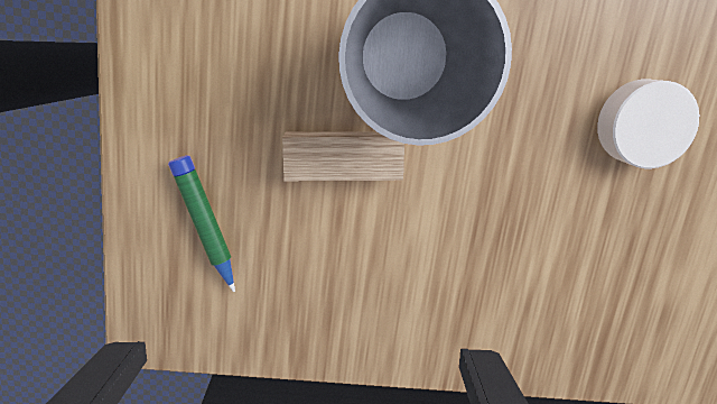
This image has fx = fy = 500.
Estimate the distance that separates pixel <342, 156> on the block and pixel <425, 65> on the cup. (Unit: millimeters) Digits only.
80

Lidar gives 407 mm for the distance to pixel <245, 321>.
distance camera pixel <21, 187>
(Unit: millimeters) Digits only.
1393

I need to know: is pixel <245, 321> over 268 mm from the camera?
Yes.

